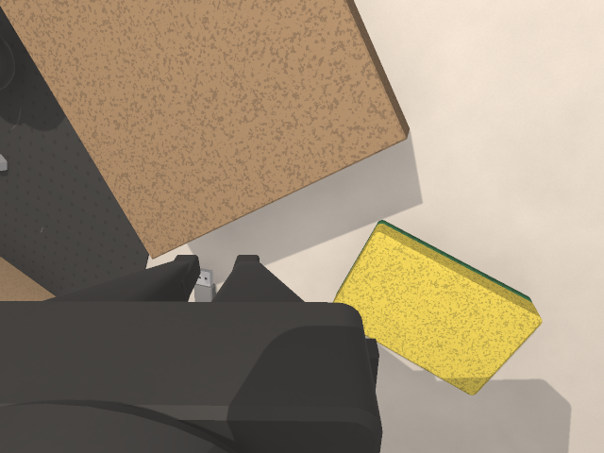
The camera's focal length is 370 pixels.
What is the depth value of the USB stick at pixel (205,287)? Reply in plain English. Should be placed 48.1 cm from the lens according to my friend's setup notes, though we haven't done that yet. About 27.7 cm from the camera.
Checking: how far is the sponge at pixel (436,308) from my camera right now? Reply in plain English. Looks like 20.9 cm.
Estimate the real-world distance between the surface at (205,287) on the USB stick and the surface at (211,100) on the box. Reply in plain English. My estimate is 15 cm.
